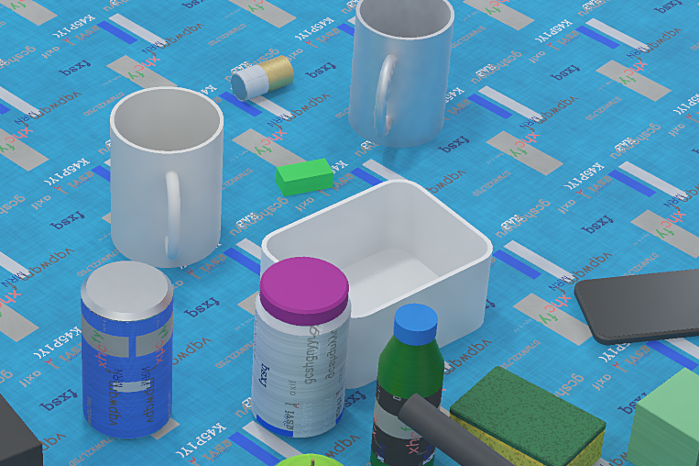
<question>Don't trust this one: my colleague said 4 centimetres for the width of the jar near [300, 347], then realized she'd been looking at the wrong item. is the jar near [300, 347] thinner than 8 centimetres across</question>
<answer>yes</answer>
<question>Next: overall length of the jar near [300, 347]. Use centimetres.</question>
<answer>My estimate is 13 centimetres.</answer>
